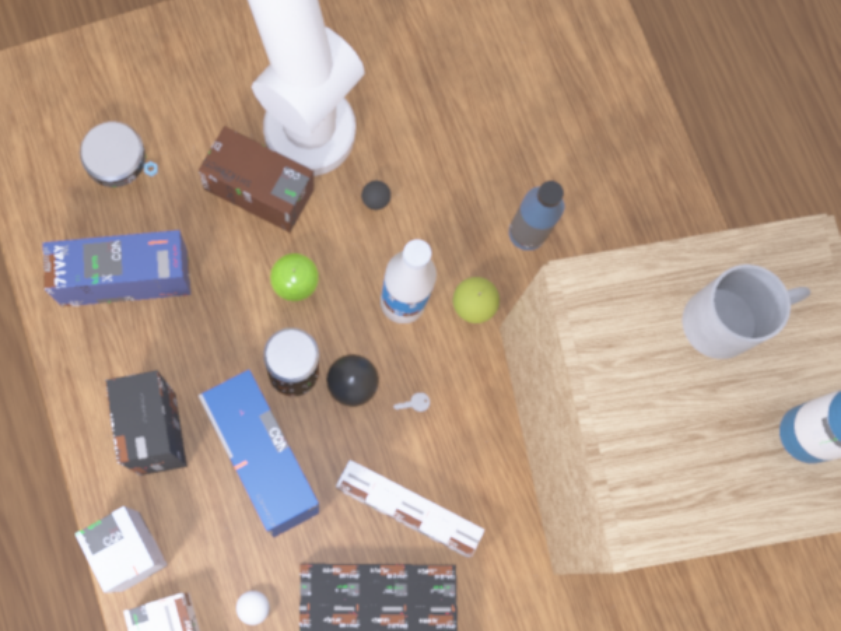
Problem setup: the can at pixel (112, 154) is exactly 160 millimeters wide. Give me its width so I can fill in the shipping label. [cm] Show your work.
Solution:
Physical size ≈ 16.0 cm (as stated)
So the width is 16.0 cm.
